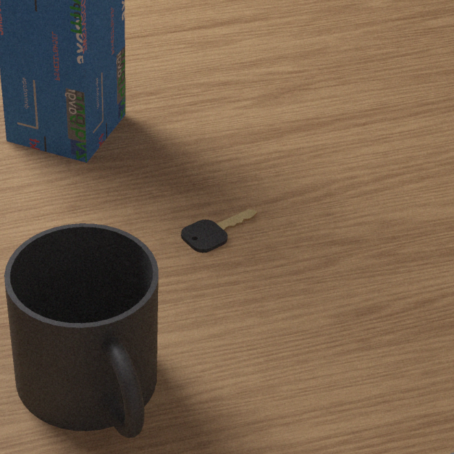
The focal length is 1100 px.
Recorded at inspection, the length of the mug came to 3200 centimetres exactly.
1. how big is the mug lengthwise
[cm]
I think there's been a mix-up: it looks like 11.3 centimetres, not 3200 centimetres.
